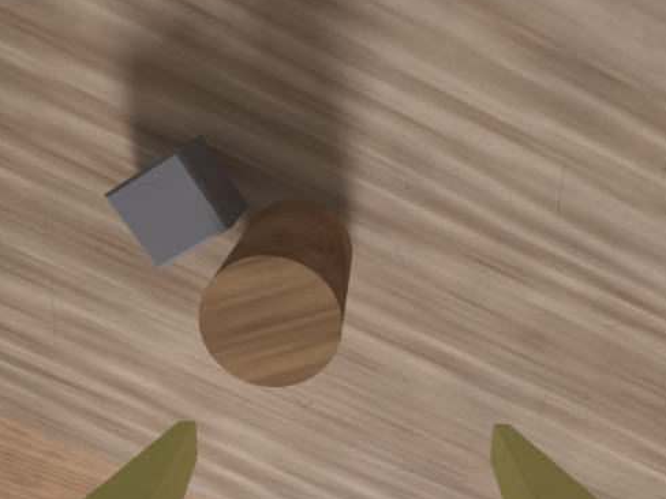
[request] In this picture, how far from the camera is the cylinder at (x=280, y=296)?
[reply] I'd say 16.7 cm.
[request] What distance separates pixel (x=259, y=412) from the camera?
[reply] About 24.7 cm from the camera.
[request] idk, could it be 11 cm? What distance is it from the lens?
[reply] It's about 24.7 cm away.
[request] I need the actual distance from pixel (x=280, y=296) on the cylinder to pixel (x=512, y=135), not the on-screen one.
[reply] Roughly 9.6 cm in a straight line.
